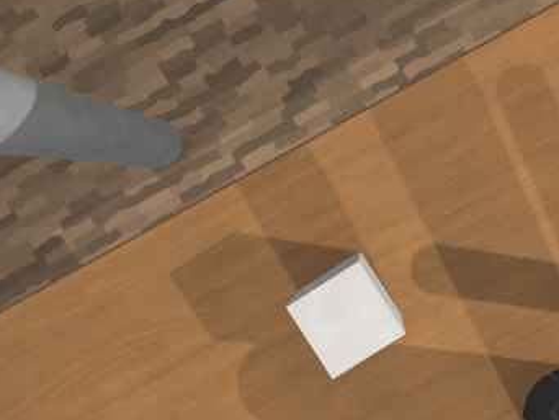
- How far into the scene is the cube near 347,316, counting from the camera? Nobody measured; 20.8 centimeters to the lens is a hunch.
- Somewhere near 33.7 centimeters.
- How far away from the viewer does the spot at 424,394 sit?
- Looks like 38.3 centimeters.
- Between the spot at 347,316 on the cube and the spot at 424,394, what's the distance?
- I get 10.1 centimeters.
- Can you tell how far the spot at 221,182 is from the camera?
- 106.3 centimeters, roughly.
